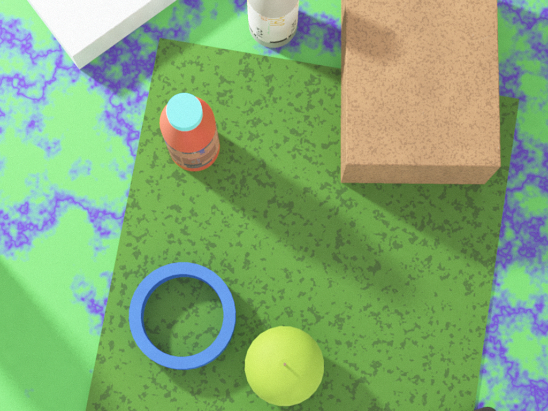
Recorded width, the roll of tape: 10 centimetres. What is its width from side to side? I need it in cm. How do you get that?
Real size ≈ 10.0 cm (your figure)
Answer: 10.0 cm
